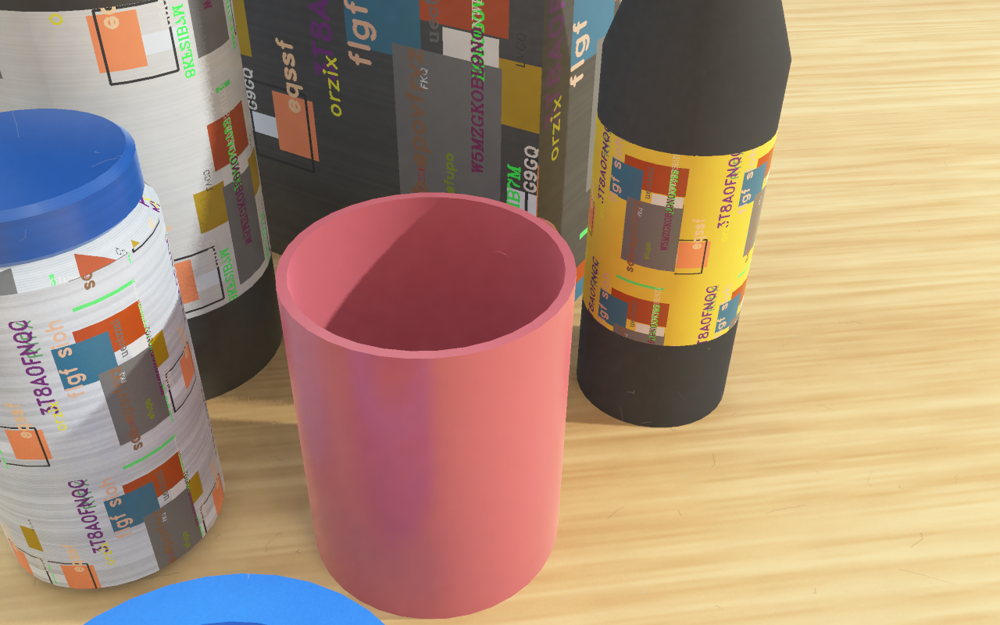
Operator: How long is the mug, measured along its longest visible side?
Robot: 13.1 cm end to end.
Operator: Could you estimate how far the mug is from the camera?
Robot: 24 cm from the camera.
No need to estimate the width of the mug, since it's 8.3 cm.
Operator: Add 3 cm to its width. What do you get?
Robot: That comes to 11.3 cm.
